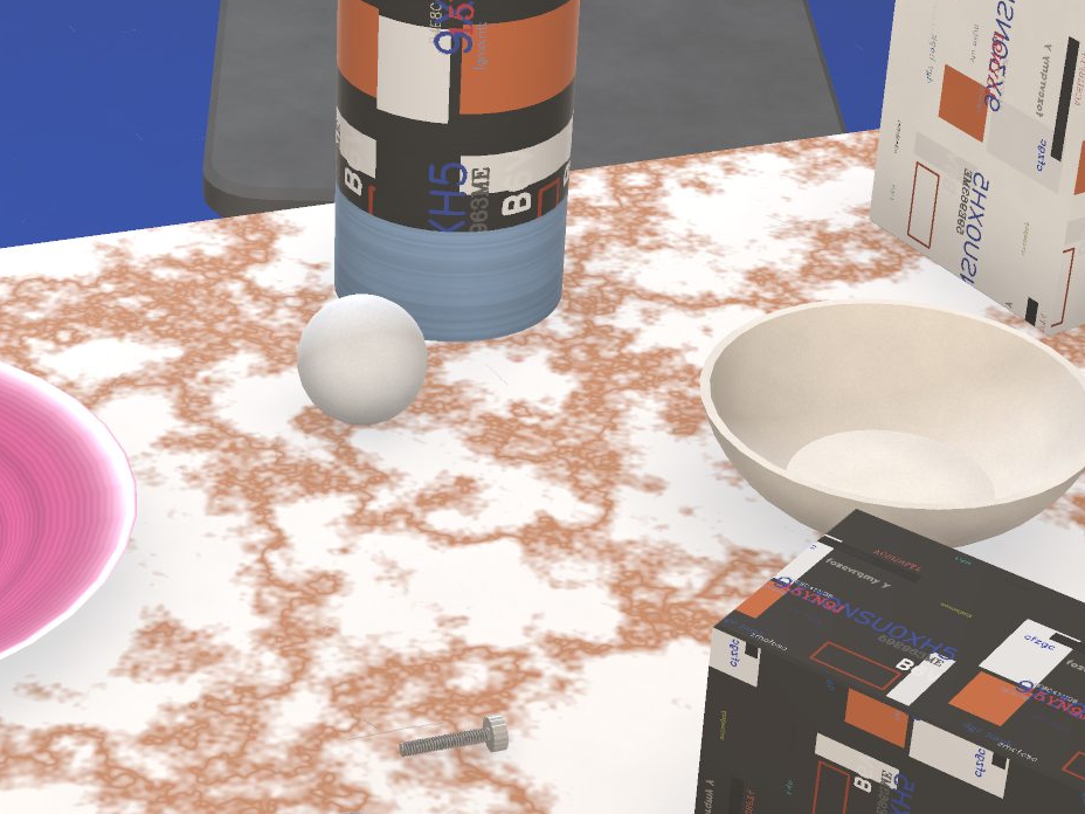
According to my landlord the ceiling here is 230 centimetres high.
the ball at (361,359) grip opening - 3.9 centimetres
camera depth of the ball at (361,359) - 88.6 centimetres
